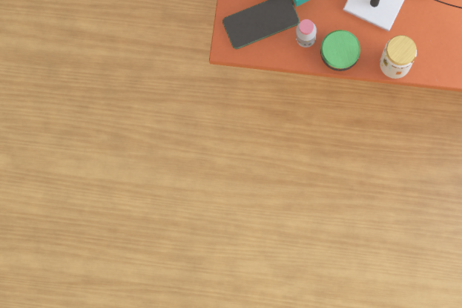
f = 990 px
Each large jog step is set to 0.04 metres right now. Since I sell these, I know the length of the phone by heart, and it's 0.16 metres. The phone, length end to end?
Using the given value, 0.16 metres.
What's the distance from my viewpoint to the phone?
2.19 metres.
